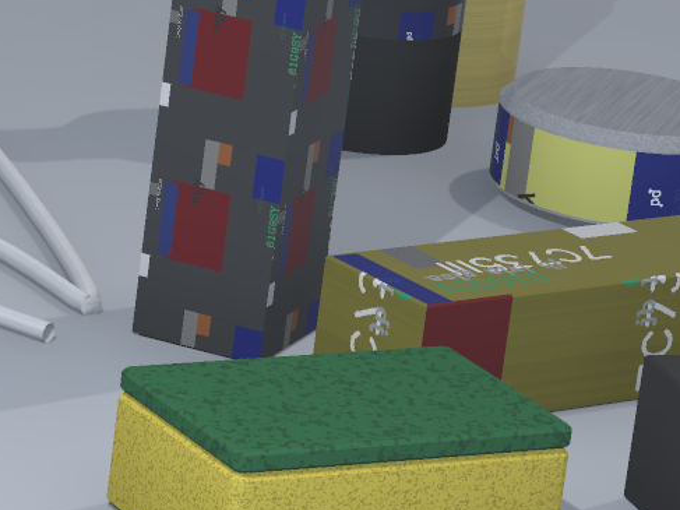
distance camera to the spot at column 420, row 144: 178 cm
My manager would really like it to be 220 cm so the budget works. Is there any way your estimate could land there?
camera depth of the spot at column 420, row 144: 178 cm
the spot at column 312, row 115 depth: 154 cm
